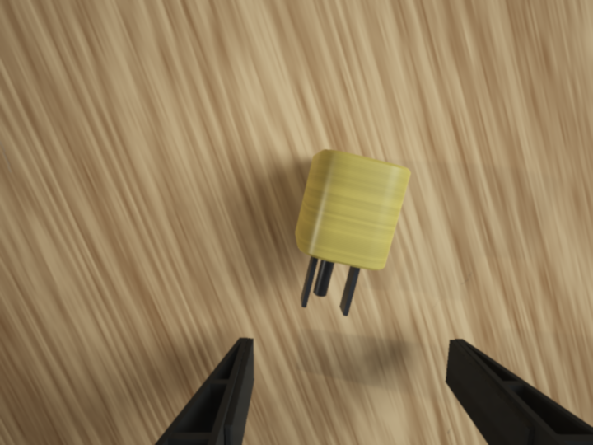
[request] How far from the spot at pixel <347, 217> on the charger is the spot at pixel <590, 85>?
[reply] about 4 inches
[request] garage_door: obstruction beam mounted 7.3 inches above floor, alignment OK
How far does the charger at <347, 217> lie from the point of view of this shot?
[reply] about 3 inches
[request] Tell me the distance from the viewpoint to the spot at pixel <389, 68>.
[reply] about 4 inches
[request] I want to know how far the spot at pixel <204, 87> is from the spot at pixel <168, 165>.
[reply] about 1 inch
